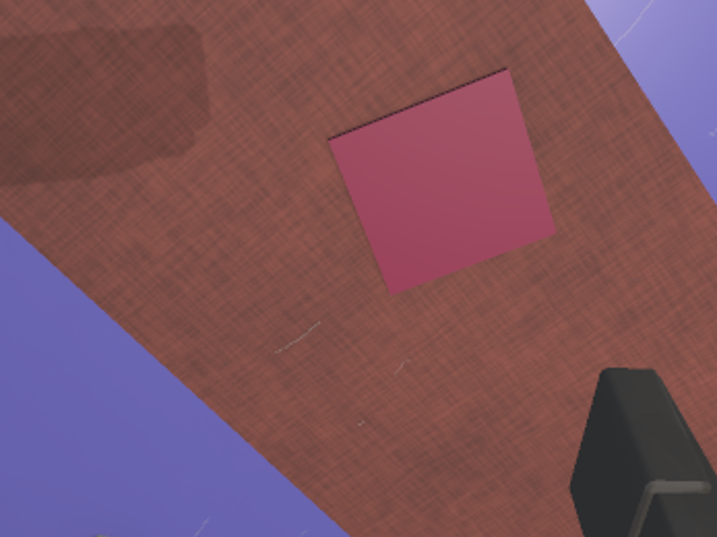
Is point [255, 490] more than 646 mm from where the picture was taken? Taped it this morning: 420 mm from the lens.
no

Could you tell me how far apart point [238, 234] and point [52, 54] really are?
103 mm

